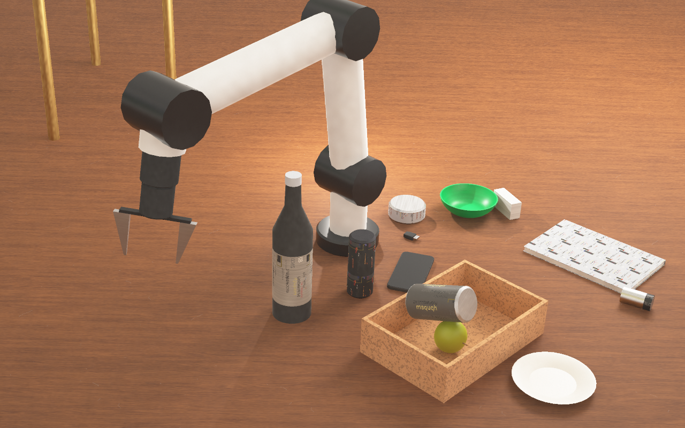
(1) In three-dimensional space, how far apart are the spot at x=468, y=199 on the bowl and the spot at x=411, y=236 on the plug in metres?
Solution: 0.23 m
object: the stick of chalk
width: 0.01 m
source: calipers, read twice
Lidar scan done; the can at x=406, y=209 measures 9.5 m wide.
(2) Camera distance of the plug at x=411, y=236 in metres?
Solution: 2.23 m
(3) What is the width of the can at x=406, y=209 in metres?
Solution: 9.5 m can't be right. It looks like about 0.08 m.
